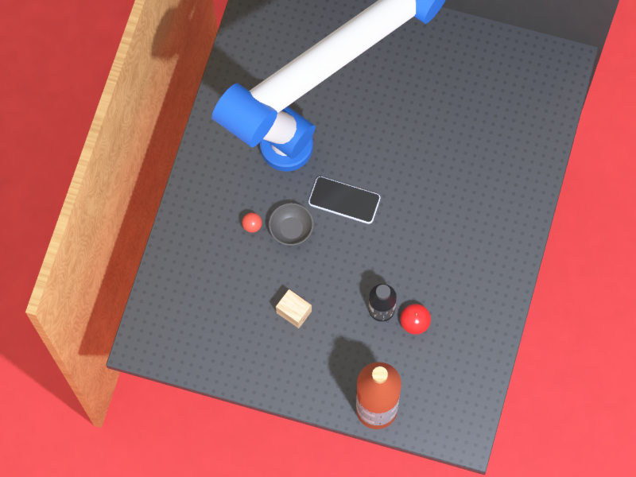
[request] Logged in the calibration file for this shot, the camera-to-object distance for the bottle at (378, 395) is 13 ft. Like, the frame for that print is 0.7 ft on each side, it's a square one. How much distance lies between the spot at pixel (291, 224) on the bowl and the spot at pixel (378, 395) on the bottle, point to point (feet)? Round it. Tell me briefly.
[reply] I get 2 ft.
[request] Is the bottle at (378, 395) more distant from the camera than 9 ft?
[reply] Yes
